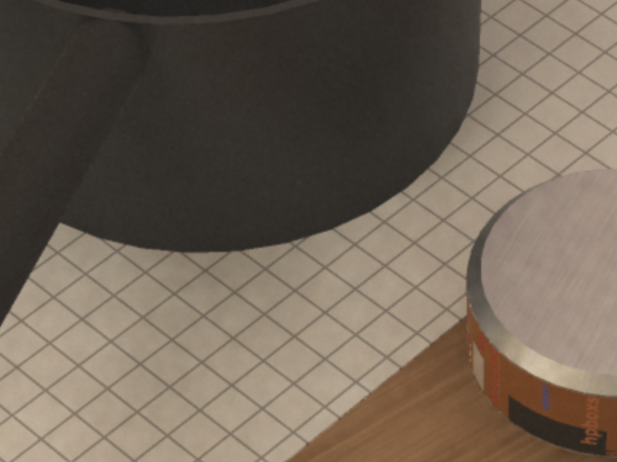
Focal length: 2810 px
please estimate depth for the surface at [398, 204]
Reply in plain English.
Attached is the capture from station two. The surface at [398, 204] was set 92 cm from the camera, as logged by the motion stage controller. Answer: The scene depth at the surface at [398, 204] is 92 cm.
